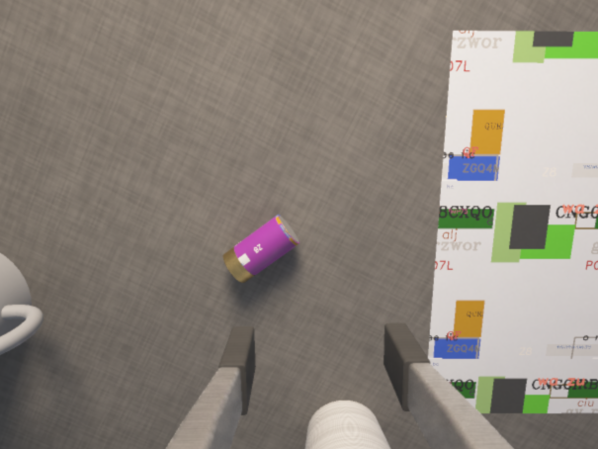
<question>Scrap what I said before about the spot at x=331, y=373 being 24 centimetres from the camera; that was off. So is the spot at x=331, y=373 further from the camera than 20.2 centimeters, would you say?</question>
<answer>Yes</answer>
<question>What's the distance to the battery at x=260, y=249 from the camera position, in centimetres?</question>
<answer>26.5 centimeters</answer>
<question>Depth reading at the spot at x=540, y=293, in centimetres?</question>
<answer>30 centimeters</answer>
